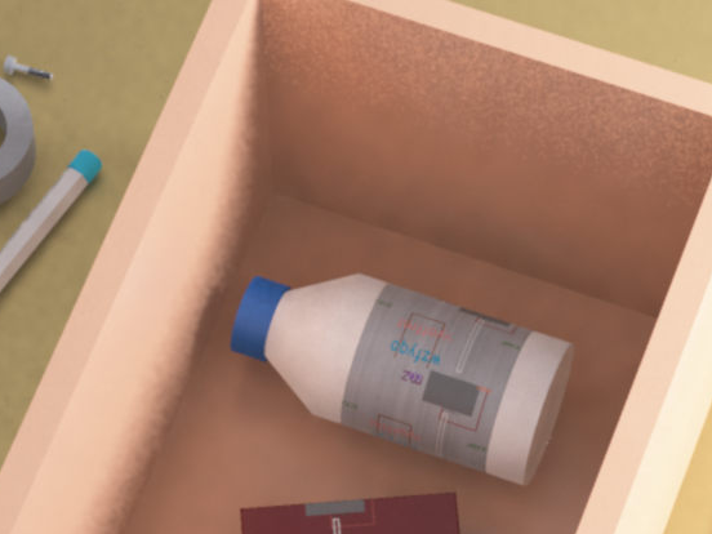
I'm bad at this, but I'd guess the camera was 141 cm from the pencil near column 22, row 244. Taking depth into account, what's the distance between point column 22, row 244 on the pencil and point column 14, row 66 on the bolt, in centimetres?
The 3D distance between point column 22, row 244 on the pencil and point column 14, row 66 on the bolt comes to 8 cm.

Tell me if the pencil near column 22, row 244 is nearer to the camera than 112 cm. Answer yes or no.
no

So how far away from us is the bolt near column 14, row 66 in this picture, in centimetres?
The range from the camera to the bolt near column 14, row 66 is 171 cm.

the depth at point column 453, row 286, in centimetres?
The range from the camera to point column 453, row 286 is 166 cm.

